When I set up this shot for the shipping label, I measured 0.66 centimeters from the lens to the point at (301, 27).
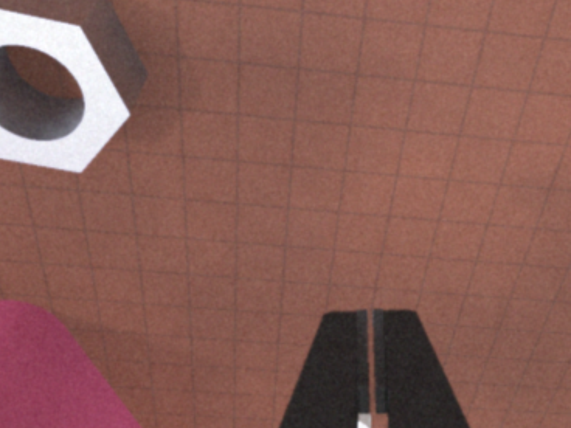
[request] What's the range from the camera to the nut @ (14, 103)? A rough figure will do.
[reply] approximately 18 centimeters
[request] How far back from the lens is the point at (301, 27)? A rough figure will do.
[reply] About 17 centimeters, going by the photo. Is 0.66 centimeters a typo?
